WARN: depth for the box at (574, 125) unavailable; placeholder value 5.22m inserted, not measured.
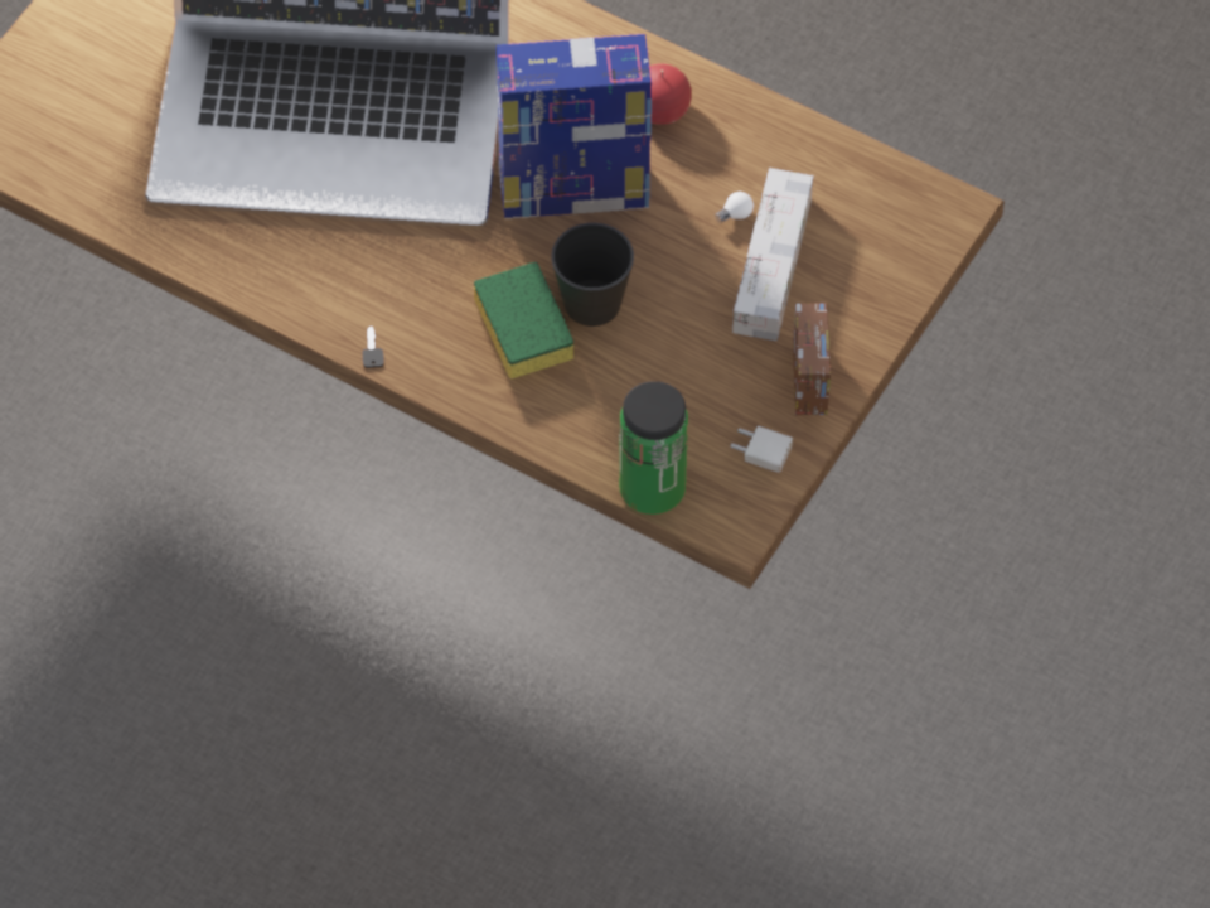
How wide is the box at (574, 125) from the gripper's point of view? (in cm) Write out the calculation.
Distance ≈ 444.0 cm
Opposite edges: (499, 132), (651, 120)
Size in the image = √((651 − 499)² + (132 − 120)²) = 152 px
Focal length ≈ 4530 px
Actual size = distance × size in the image ÷ focal length = 444.0 × 152 ÷ 4530 = 14.9 cm
